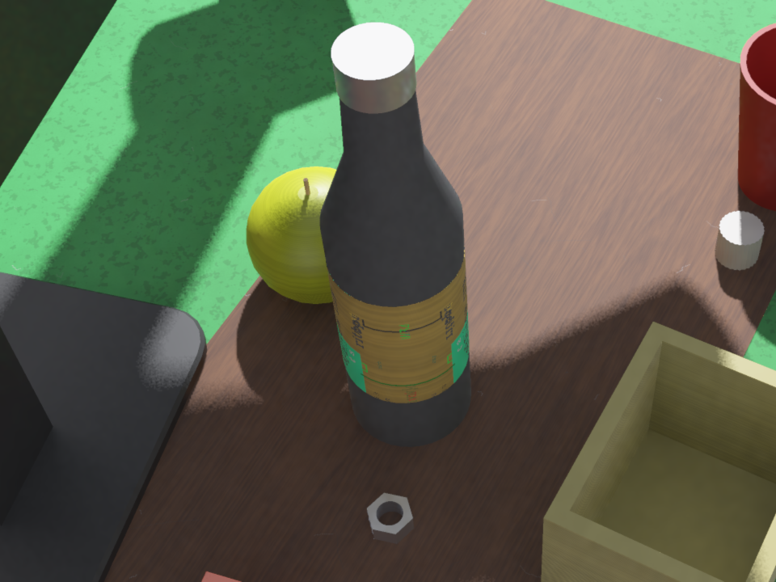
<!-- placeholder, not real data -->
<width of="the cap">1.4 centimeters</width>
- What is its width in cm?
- I'd estimate 2.2 cm.
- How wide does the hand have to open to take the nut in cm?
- It's about 1.9 cm across.
